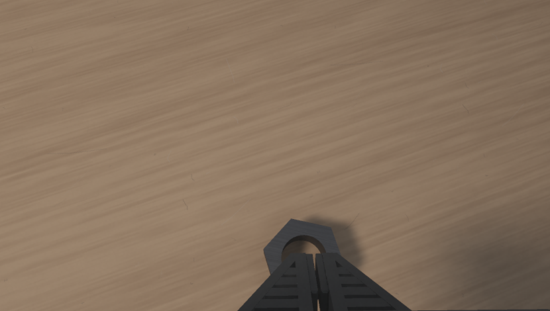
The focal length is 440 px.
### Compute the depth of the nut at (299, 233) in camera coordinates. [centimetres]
23.5 cm.

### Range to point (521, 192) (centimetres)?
26.6 cm.

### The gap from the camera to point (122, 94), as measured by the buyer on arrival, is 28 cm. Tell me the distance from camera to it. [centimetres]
28 cm.

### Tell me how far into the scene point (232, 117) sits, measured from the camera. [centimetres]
27.6 cm.

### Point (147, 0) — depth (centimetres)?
30.4 cm.

